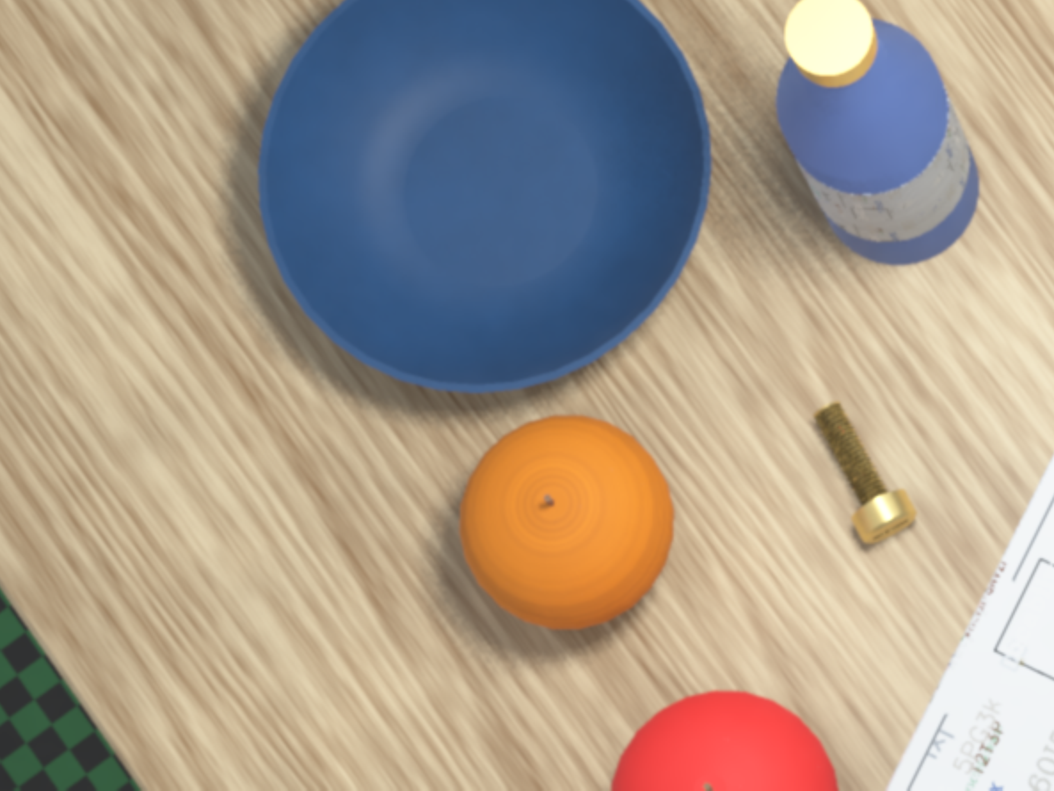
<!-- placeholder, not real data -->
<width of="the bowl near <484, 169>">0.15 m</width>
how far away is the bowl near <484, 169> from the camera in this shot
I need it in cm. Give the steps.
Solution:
True size ≈ 17.1 cm
Edge pixels: (323, 331), (646, 8)
Apparent size = sqrt((646 - 323)^2 + (331 - 8)^2) = 457 px
Focal length ≈ 7010 px
Distance from the camera = focal length * true size / apparent size = 7010 * 17.1 / 457 = 262.3 cm
